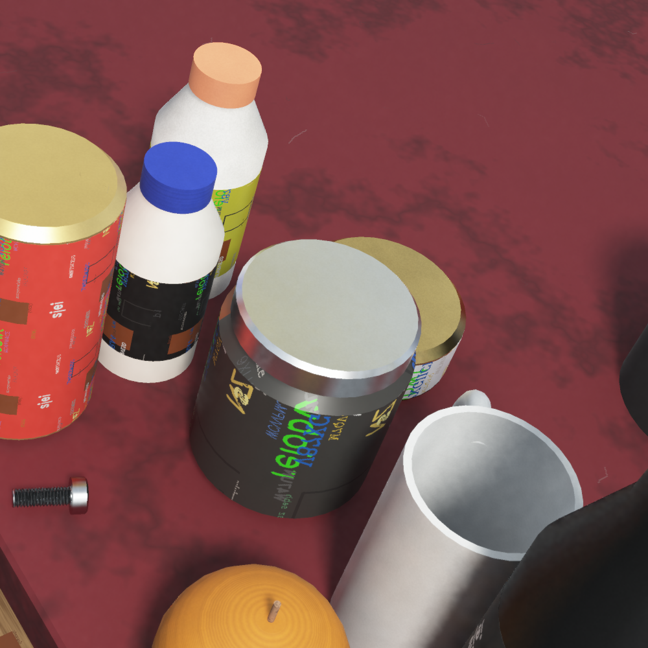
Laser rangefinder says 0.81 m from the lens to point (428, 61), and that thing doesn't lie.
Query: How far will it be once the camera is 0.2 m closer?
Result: 0.61 m
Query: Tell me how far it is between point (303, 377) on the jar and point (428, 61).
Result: 0.41 m
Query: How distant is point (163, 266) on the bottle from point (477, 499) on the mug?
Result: 0.161 m
